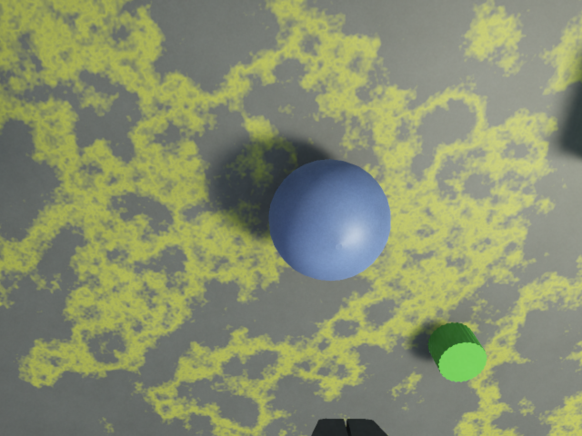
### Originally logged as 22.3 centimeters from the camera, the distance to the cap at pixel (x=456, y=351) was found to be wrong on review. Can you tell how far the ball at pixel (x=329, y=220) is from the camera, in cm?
22.7 centimeters from the camera.

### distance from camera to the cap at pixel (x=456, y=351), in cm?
Estimated at 30.4 centimeters.

